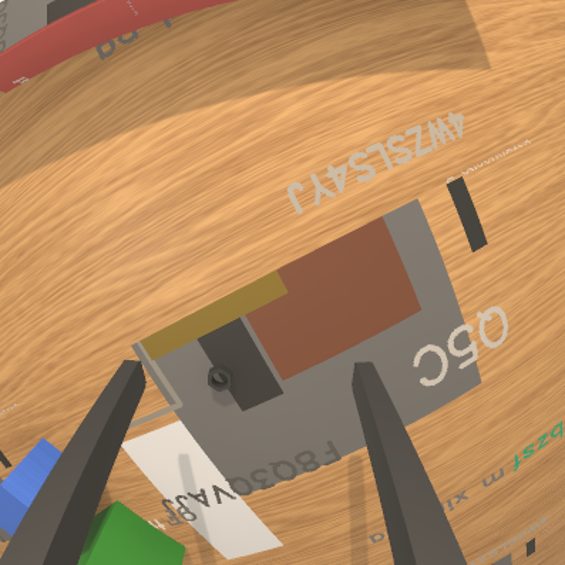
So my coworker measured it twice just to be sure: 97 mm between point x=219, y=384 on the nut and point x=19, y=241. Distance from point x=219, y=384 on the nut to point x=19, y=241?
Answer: I get 97 mm.
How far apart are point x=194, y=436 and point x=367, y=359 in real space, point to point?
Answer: Straight line: 74 mm.
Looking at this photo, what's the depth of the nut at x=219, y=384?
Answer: 121 mm from the camera.
